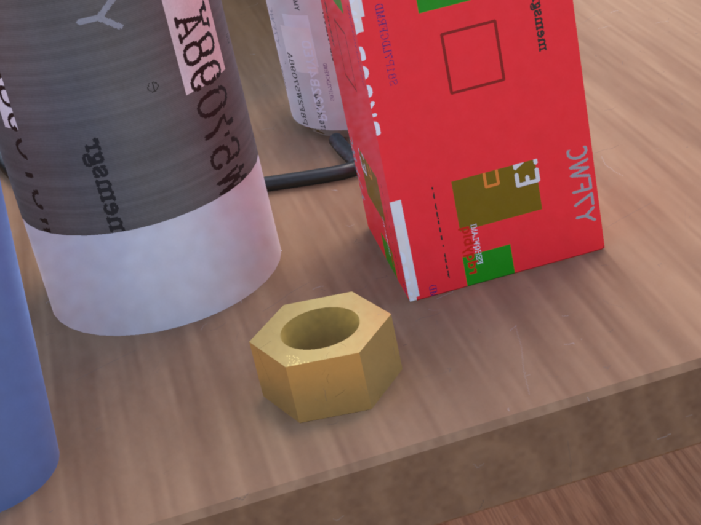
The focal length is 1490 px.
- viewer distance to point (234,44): 30.8 in
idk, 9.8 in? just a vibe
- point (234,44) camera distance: 30.8 in
